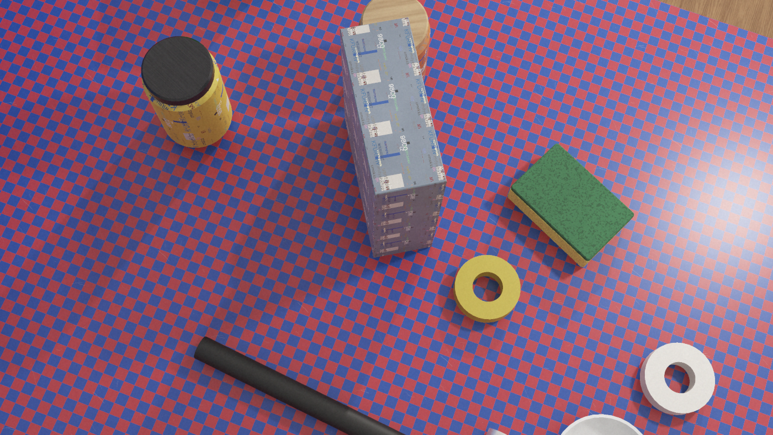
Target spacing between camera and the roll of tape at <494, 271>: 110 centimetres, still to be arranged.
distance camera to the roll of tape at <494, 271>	101 centimetres
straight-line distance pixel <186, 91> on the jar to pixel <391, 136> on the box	23 centimetres
